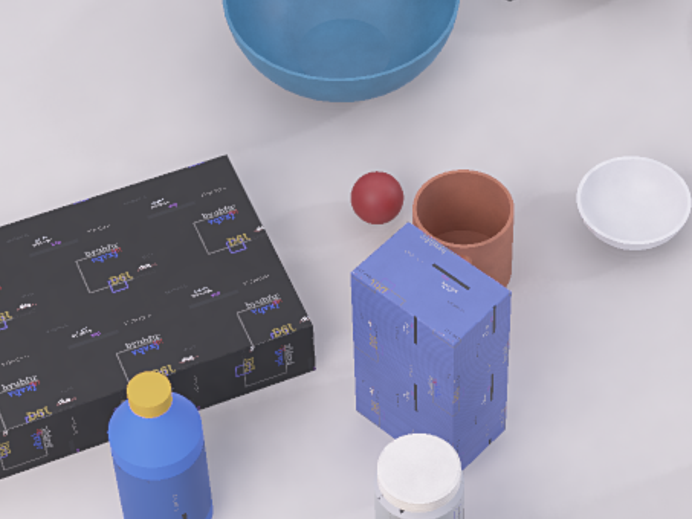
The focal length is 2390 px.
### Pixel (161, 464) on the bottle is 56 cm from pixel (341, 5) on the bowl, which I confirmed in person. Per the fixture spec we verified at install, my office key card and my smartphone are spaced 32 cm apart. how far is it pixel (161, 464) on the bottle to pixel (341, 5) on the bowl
56 cm

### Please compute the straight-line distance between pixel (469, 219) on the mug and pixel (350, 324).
13 cm

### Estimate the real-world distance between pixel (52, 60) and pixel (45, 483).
43 cm

